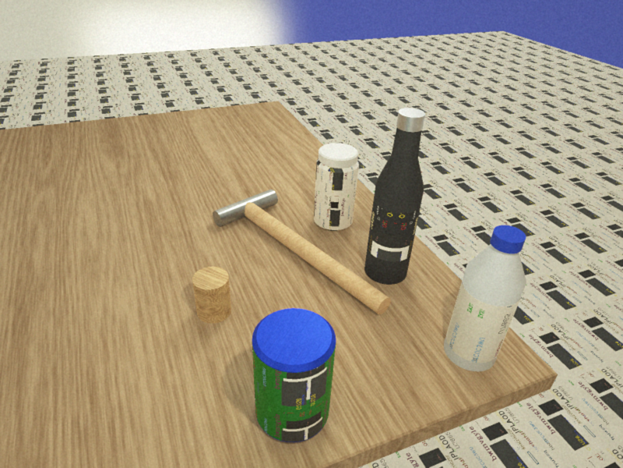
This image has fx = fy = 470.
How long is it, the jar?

My estimate is 13.4 cm.

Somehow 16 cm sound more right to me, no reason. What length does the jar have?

13.4 cm end to end.

